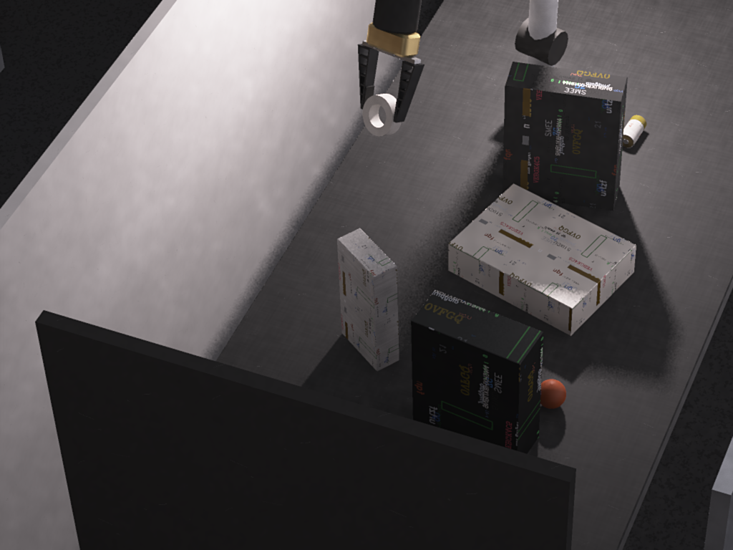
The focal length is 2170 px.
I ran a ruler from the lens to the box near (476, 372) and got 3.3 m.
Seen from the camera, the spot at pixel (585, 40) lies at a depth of 4.15 m.
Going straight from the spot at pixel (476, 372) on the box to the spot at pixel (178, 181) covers 0.92 m.
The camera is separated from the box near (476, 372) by 3.3 m.
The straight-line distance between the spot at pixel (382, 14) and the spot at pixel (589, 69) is 0.76 m.
